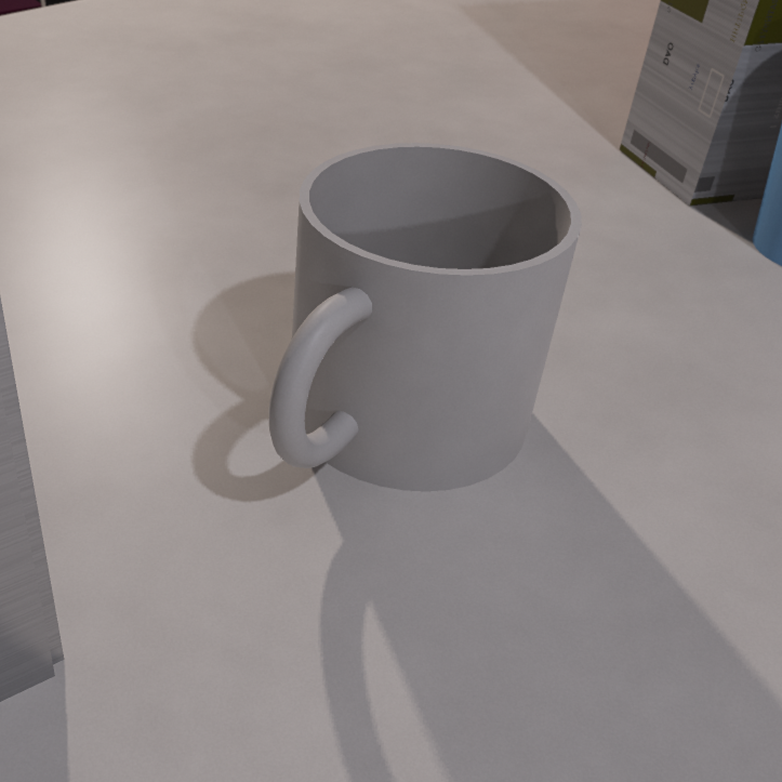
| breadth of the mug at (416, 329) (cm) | 7.8 |
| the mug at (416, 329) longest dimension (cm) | 11.4 |
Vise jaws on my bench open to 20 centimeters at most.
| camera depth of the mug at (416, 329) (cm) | 26.6 |
